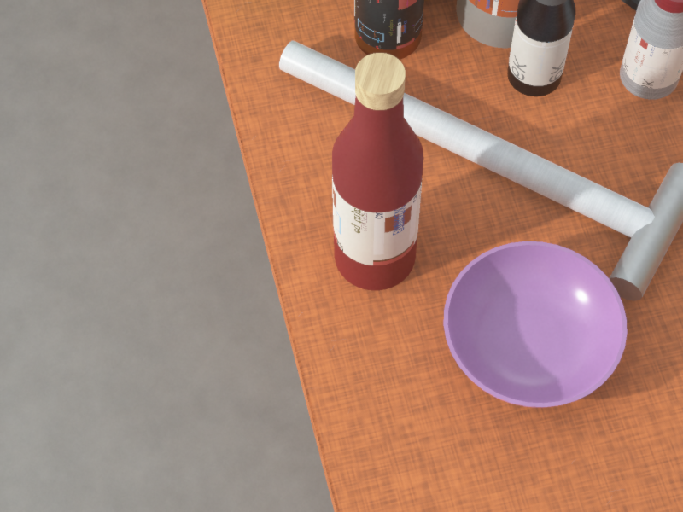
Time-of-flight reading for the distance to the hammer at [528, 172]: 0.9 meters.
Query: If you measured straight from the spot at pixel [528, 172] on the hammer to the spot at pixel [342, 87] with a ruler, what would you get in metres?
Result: 0.132 meters
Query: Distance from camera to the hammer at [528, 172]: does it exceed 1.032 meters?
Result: No
